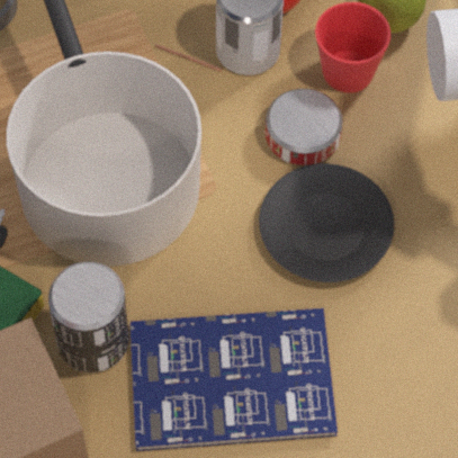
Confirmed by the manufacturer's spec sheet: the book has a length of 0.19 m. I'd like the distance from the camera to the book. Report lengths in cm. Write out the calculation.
True span = 19.0 cm (from the question)
Edges: (133, 386), (330, 371)
Apparent span = sqrt((330 - 133)^2 + (386 - 371)^2) = 198 px
Focal length ≈ 1620 px
Distance = focal length * true span / apparent span = 1620 * 19.0 / 198 = 155.5 cm
